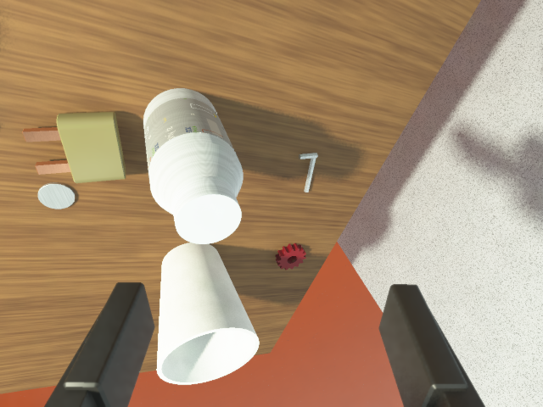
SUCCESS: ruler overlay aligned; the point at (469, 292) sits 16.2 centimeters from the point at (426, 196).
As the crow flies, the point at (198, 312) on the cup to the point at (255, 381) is 239 centimeters.
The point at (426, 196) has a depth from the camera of 56.9 centimeters.
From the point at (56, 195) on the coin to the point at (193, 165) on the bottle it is 12.7 centimeters.
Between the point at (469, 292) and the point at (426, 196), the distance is 16.2 centimeters.
